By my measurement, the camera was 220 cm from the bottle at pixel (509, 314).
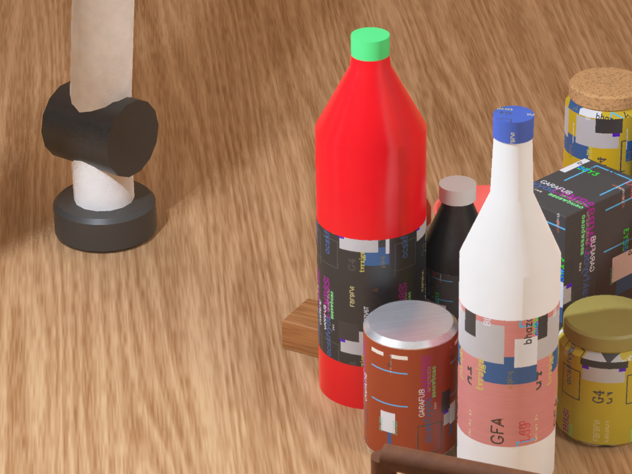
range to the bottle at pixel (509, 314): 220 cm.
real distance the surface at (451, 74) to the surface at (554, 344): 94 cm.
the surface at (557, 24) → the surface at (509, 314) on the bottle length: 113 cm.
